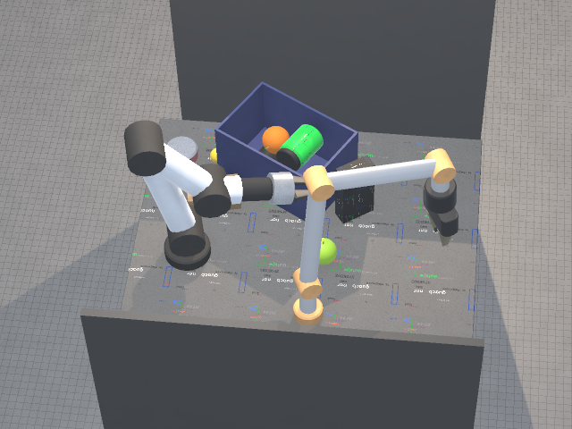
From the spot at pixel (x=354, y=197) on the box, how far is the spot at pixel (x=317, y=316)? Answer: 0.34m
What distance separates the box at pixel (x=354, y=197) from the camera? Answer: 4.09m
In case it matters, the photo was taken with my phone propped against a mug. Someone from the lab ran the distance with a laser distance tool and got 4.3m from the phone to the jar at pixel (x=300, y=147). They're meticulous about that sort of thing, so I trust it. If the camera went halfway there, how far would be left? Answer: 2.15m
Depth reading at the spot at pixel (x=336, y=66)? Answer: 4.8m
